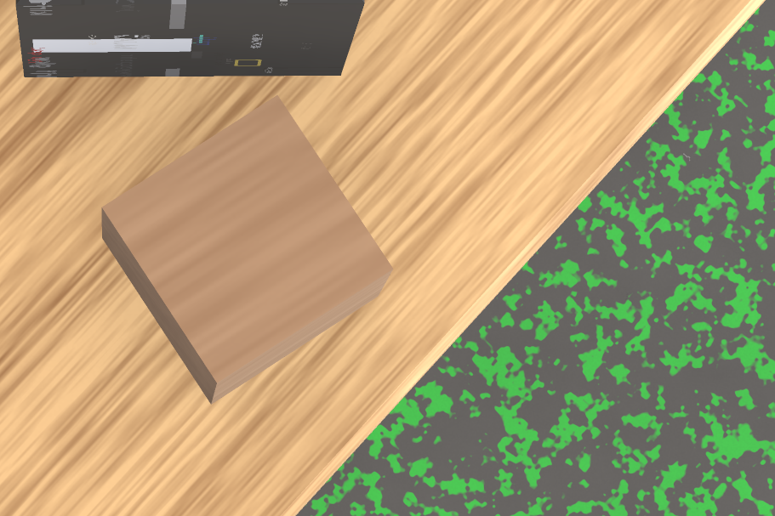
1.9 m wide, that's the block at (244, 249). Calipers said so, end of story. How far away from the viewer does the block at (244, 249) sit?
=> around 28.5 in
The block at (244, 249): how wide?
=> That 1.9 m doesn't fit this picture. I'd estimate 1.9 in.
